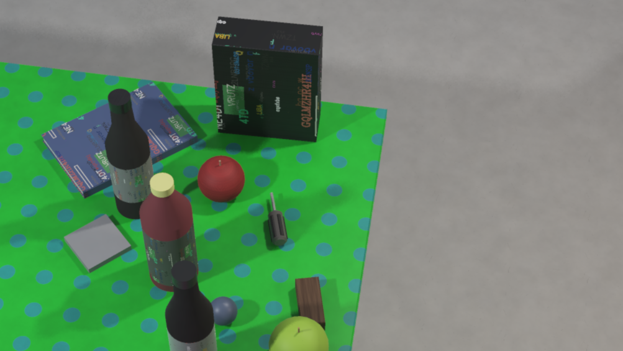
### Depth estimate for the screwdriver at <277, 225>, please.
Somewhere near 1.73 meters.

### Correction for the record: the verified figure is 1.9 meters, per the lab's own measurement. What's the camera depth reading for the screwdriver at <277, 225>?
Depth: 1.9 meters.

